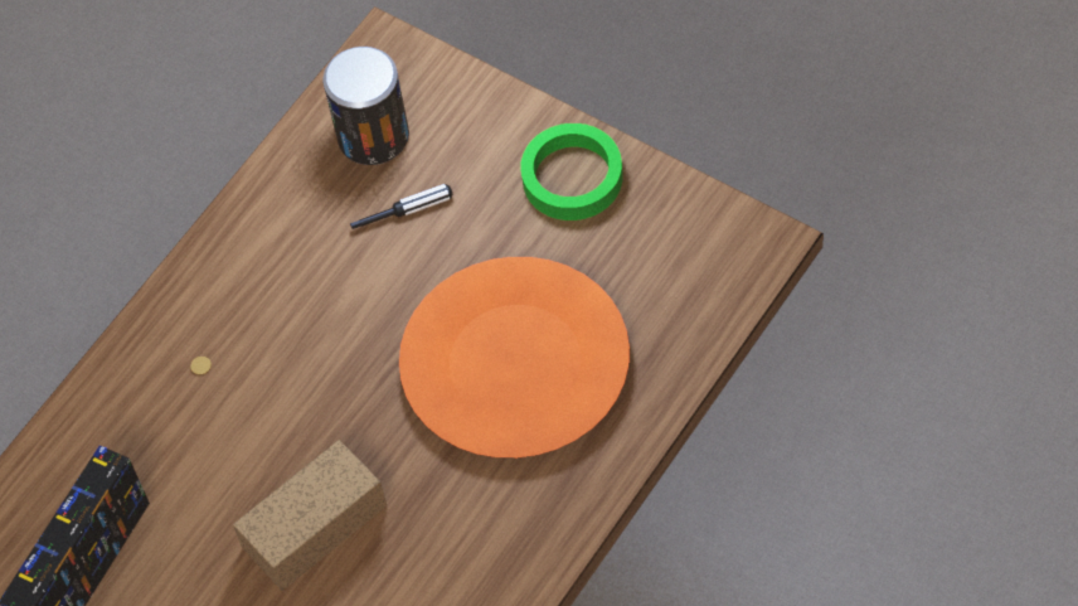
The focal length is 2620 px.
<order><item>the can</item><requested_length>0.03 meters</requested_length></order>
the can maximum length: 0.12 meters
